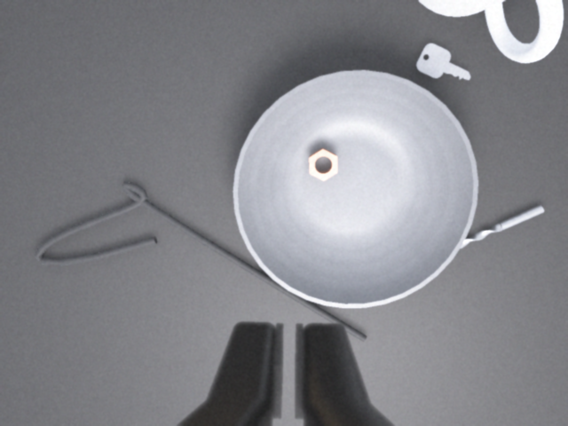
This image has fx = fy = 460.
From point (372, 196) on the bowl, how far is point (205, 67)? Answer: 0.15 m
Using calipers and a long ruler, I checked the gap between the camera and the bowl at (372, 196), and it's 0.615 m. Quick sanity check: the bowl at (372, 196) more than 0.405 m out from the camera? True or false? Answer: True
